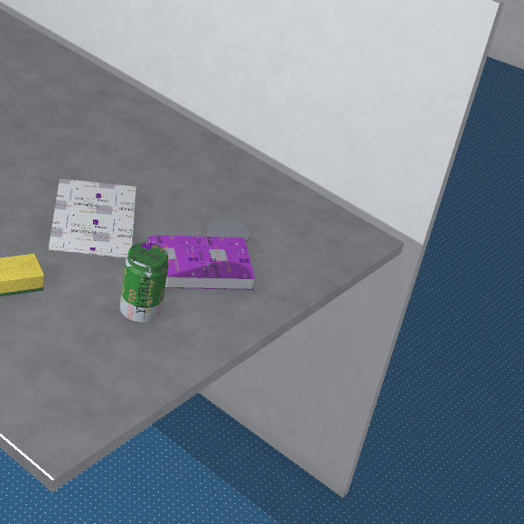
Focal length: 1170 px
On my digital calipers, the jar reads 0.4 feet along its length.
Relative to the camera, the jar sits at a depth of 5.7 feet.
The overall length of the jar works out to 0.4 feet.
